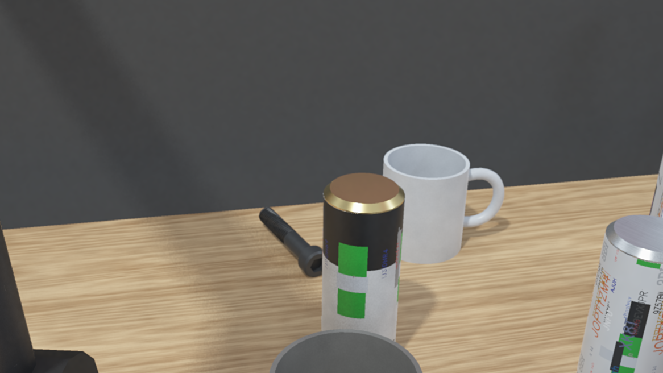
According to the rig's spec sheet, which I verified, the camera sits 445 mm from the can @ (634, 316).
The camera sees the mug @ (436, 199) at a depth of 637 mm.
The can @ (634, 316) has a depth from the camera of 445 mm.
